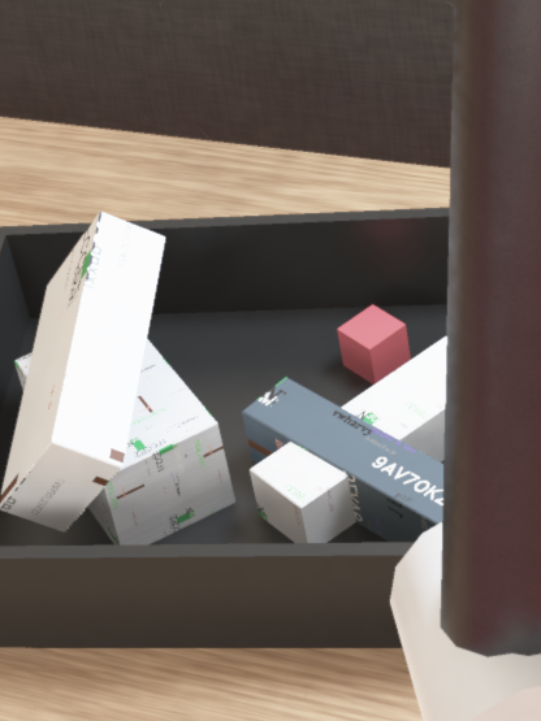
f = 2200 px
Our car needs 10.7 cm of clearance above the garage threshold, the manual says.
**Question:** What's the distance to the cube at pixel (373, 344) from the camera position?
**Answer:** 136.4 cm

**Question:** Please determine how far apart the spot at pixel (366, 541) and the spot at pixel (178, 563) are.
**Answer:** 13.6 cm

